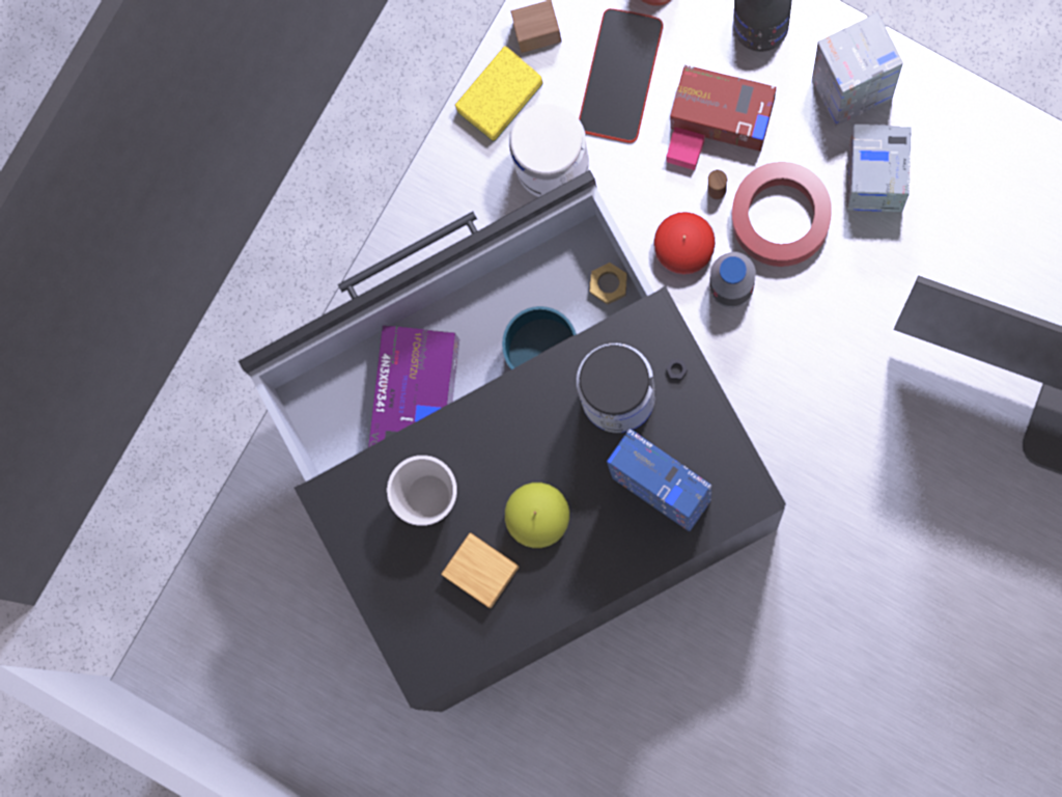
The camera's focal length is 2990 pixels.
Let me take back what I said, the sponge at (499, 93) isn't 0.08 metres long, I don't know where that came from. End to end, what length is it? 0.1 metres
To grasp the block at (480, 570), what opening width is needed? 0.06 metres
